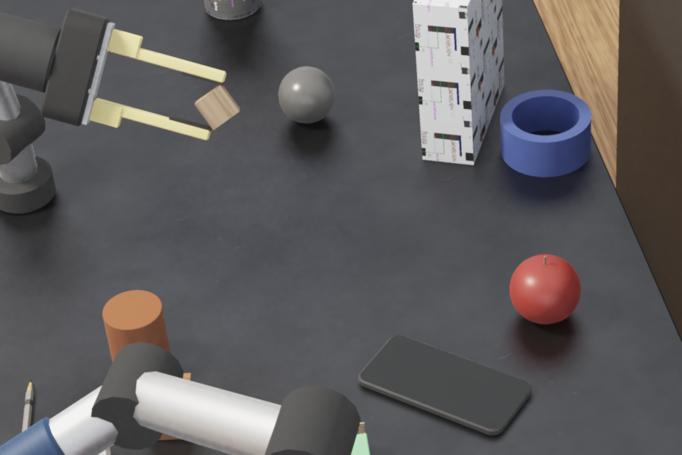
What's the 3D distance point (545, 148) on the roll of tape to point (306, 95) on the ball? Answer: 0.29 meters
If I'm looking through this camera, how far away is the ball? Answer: 2.12 meters
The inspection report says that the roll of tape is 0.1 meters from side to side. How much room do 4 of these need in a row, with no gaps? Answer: 0.4 meters
